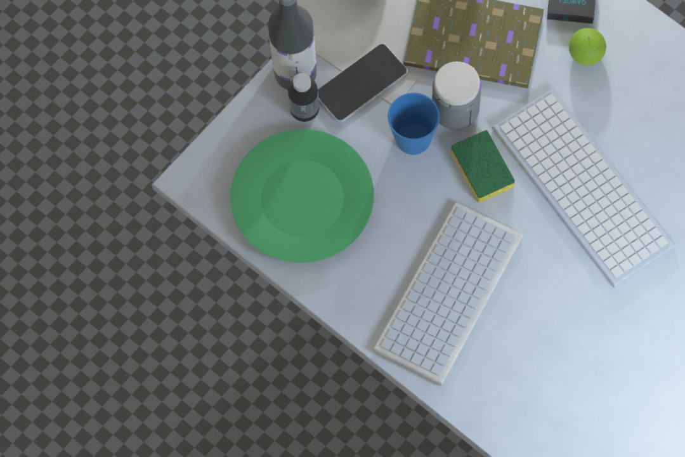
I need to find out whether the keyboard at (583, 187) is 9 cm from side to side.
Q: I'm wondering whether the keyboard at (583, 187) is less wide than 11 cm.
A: no
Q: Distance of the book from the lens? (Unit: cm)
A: about 379 cm
